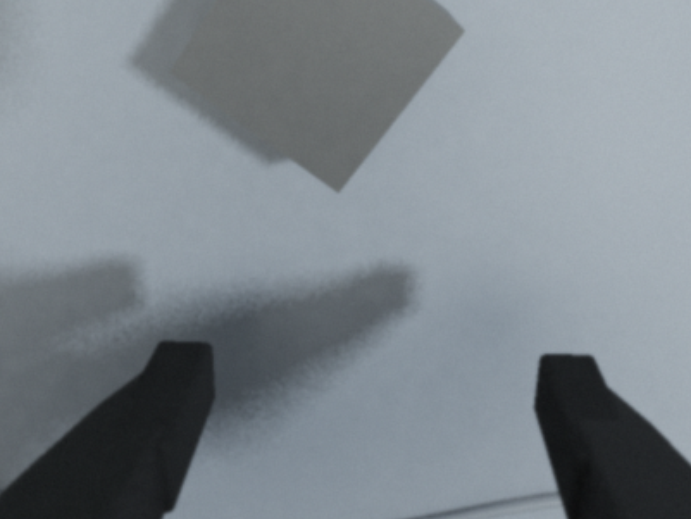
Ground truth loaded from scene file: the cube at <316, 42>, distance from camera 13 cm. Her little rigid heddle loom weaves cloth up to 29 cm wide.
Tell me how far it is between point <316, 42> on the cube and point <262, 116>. Roughly 1.5 cm
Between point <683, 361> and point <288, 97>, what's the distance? Roughly 11.8 cm
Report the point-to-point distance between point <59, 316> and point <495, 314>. Roughly 10.1 cm
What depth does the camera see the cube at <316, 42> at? 13 cm
